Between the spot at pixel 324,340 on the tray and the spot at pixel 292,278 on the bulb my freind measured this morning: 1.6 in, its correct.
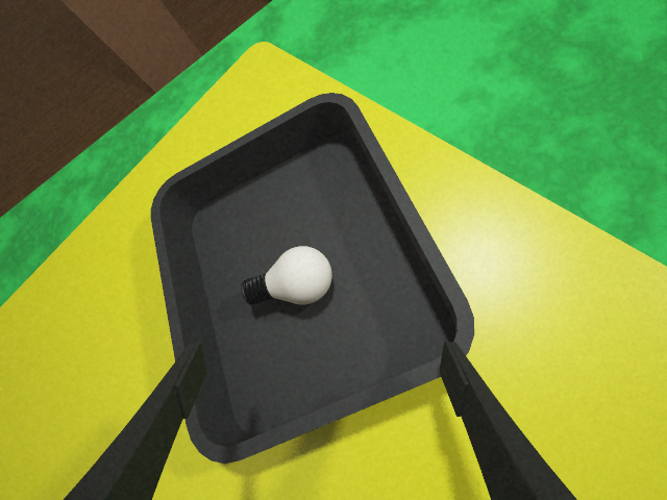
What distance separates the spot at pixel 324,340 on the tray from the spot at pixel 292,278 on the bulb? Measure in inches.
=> Straight line: 1.6 in.
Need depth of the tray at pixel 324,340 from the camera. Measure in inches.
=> Depth: 7.4 in.
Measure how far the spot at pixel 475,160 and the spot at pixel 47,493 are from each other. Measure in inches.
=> 12.5 in
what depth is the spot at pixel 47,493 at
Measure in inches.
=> The camera is 8.3 in from the spot at pixel 47,493.
